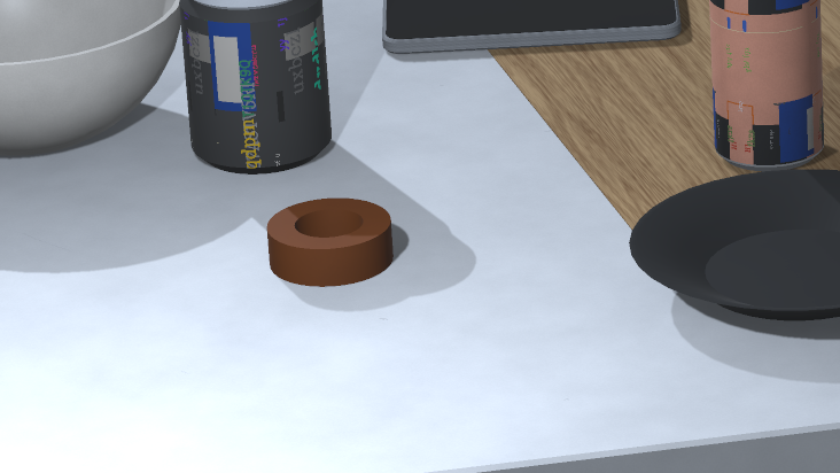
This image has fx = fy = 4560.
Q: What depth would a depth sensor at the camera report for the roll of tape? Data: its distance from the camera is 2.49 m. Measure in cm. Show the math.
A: Depth = 249.0 cm (as stated)
So the depth is 249.0 cm.
